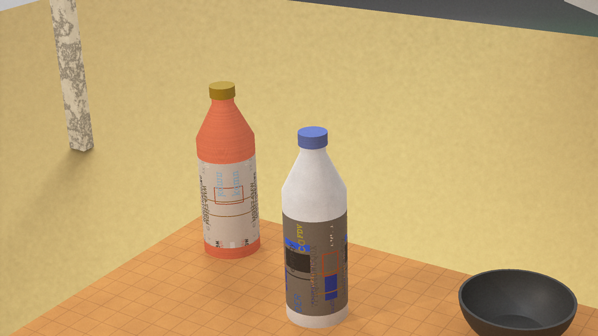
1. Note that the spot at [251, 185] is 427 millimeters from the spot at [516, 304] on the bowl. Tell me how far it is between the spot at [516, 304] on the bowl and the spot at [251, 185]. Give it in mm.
Based on your figure, 427 millimeters.
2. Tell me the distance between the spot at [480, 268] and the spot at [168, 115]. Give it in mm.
It comes to 2355 millimeters.
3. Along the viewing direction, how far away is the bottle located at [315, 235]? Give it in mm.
That's 1200 millimeters.
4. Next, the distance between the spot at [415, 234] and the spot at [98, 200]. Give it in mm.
I get 1481 millimeters.
